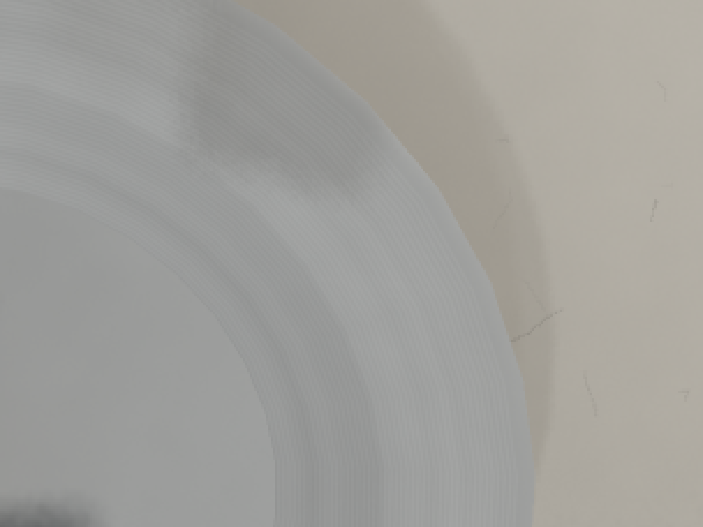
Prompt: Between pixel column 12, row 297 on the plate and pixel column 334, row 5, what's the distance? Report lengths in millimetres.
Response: 78

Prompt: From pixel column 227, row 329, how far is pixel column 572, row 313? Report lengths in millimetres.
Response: 66

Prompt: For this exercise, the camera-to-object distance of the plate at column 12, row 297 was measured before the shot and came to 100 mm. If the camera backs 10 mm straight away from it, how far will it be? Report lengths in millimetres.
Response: 110

